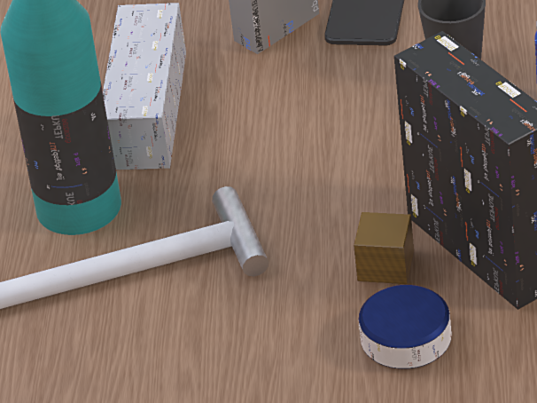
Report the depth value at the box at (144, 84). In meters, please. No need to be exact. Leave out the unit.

2.8

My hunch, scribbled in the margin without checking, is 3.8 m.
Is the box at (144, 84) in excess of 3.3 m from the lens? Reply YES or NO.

NO.

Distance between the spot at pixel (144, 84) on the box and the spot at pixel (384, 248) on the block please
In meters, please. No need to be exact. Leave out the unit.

0.3

